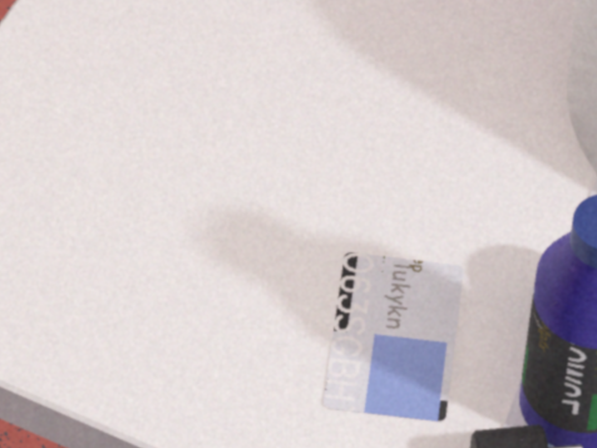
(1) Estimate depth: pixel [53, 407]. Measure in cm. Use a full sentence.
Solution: The camera sees pixel [53, 407] at a depth of 180cm.
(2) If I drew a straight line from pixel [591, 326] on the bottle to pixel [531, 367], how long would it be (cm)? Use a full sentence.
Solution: The Euclidean distance from pixel [591, 326] on the bottle to pixel [531, 367] measures 6cm.
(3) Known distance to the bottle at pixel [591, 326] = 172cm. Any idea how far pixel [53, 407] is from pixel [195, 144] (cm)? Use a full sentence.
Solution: The straight-line distance between pixel [53, 407] and pixel [195, 144] is 16cm.
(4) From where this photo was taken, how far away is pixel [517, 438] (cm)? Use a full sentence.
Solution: The distance from the camera to pixel [517, 438] is 176cm.
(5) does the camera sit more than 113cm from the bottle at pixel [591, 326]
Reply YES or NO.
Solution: YES
